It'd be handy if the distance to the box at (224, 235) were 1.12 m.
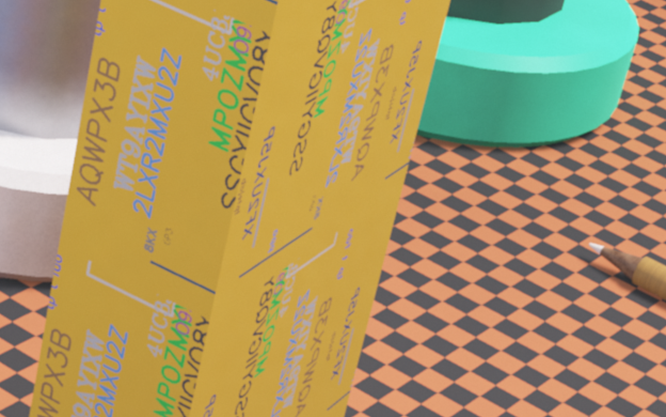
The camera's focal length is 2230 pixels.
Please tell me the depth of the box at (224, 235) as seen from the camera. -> 0.439 m
